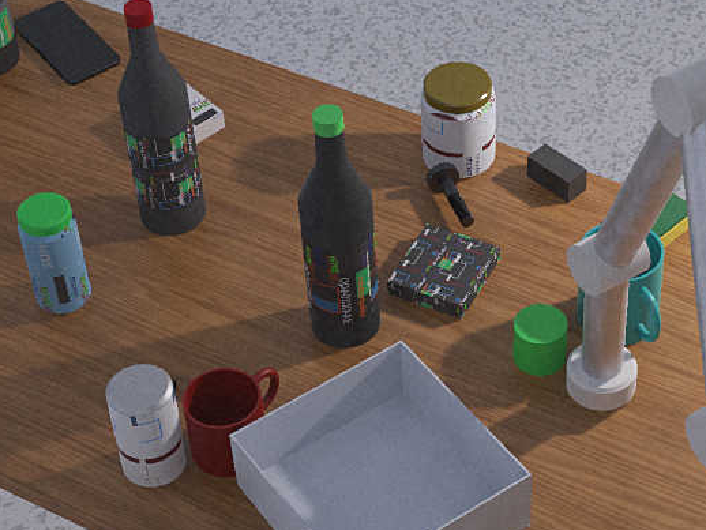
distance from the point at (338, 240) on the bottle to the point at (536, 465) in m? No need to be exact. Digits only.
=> 0.3
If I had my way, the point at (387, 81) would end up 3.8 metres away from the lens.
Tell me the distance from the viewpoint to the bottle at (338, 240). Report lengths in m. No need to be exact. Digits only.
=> 1.9
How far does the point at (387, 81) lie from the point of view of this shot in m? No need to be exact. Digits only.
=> 3.5
